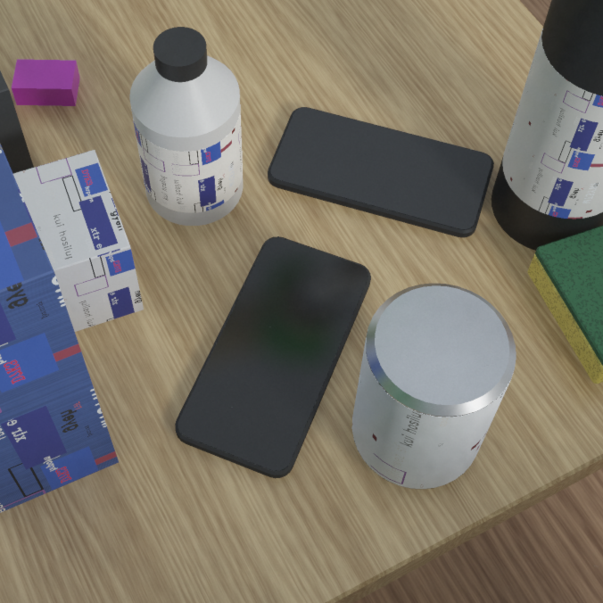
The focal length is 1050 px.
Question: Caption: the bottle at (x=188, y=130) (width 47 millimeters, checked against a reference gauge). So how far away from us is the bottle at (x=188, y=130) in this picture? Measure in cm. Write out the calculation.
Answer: Real size ≈ 4.7 cm, as given
Opposite edges: (135, 134), (240, 117)
Size in the image = √((240 − 135)² + (134 − 117)²) = 106 px
Depth = focal length × real size / size in the image = 1050 × 4.7 / 106 = 46.6 cm
